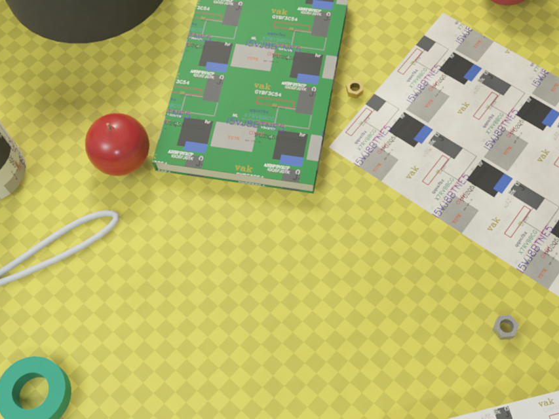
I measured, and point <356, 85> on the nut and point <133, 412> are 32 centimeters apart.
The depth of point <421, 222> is 61 centimeters.
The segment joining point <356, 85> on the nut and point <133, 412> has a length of 32 centimeters.
